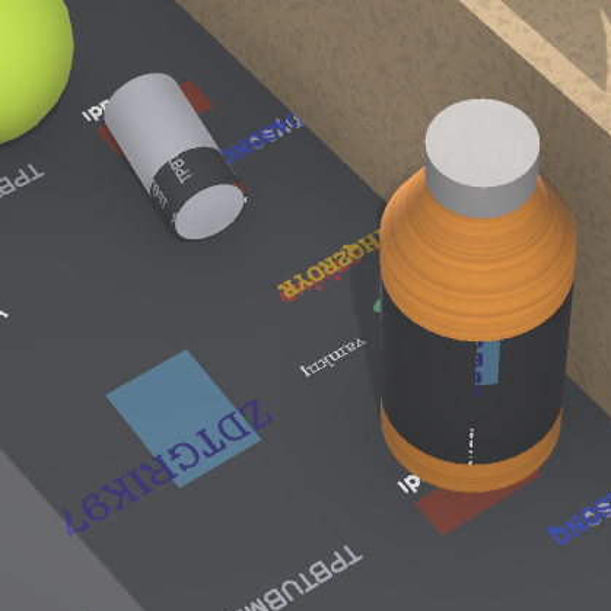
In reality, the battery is 2.5cm wide.
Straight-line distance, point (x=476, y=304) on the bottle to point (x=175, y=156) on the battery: 15.2cm.
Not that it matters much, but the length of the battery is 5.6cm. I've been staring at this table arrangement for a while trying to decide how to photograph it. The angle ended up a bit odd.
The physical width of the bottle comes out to 5.3cm.
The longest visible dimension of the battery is 5.6cm.
